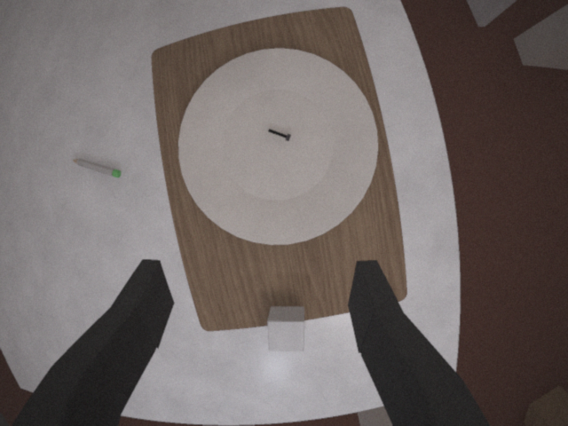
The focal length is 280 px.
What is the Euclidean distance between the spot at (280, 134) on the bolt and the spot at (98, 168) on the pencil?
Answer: 23.2 centimeters
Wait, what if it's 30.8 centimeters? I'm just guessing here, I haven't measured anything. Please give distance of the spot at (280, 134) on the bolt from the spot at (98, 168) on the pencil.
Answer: 23.2 centimeters
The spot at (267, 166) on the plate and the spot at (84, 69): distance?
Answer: 30.8 centimeters
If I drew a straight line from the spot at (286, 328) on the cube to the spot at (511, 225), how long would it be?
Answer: 153.9 centimeters
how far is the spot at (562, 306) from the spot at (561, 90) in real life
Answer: 146.7 centimeters
